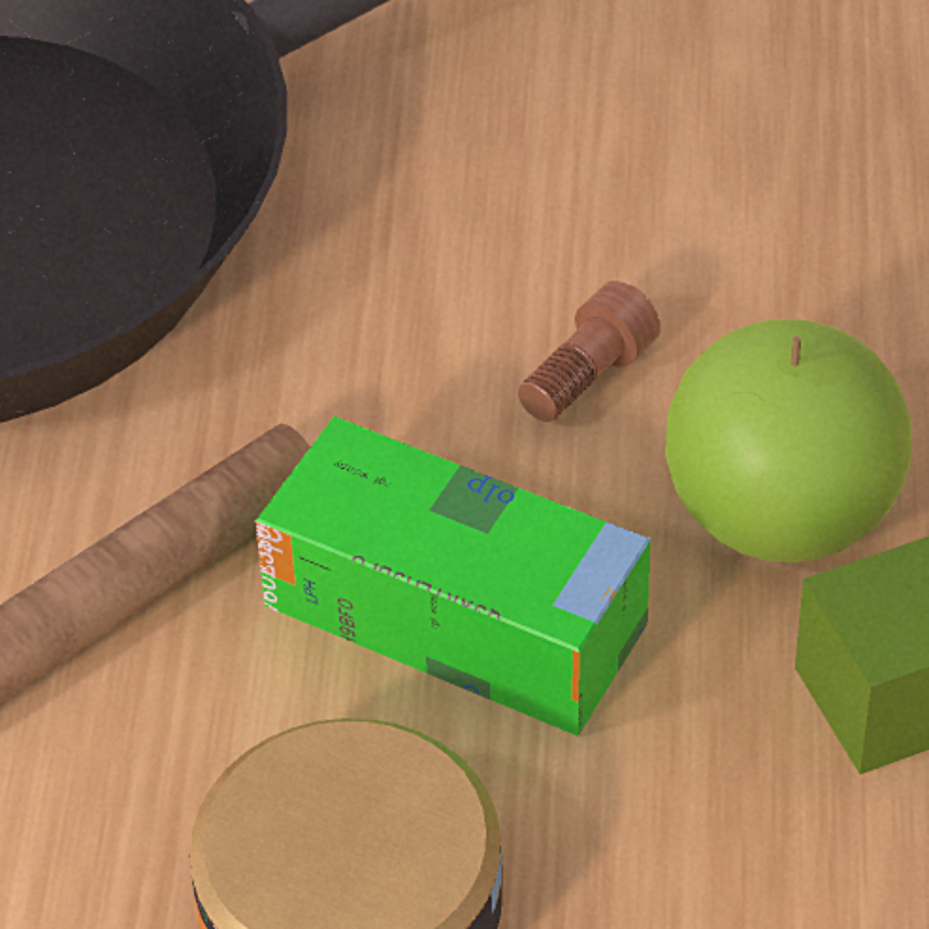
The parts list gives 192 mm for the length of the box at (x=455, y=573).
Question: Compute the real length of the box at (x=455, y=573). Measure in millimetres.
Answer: 192 mm.

